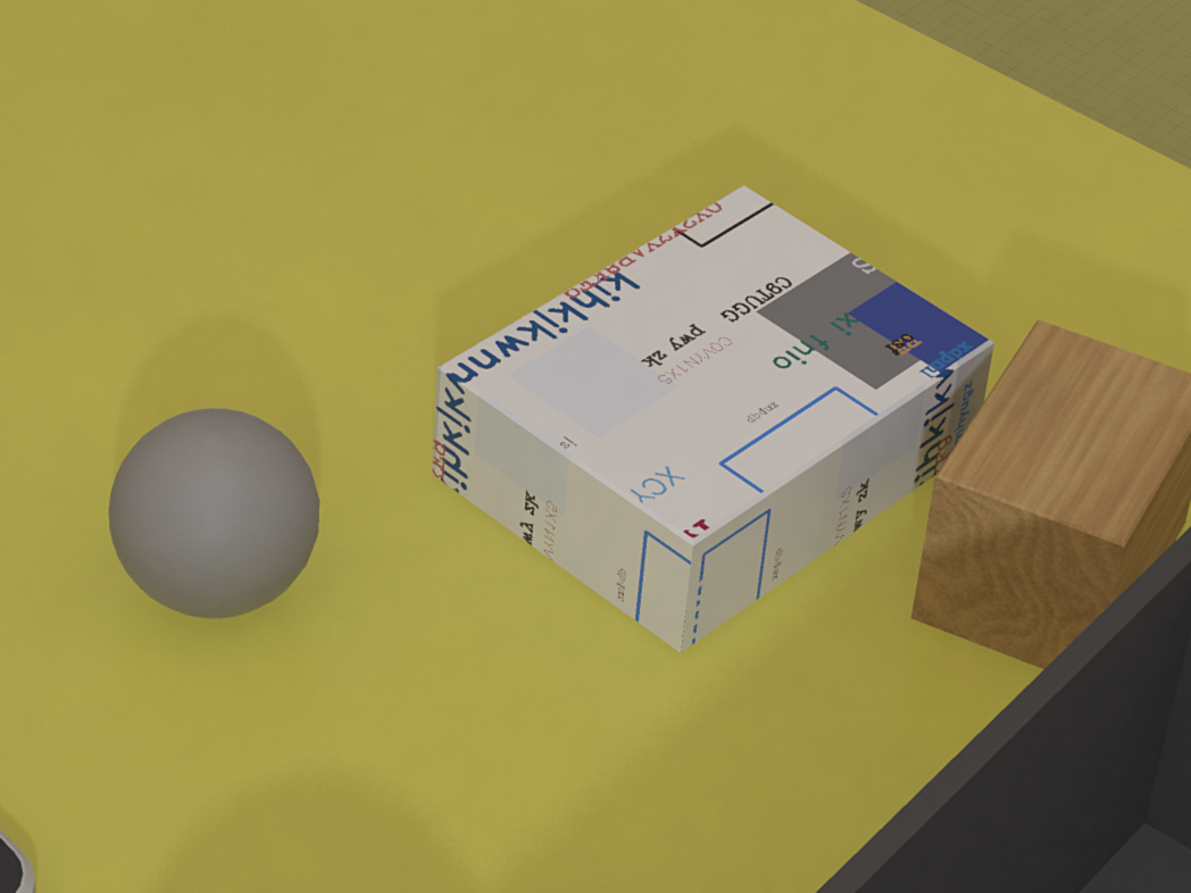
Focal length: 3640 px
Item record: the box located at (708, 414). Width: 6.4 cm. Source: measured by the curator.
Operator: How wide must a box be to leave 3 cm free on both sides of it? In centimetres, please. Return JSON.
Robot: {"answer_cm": 12.4}
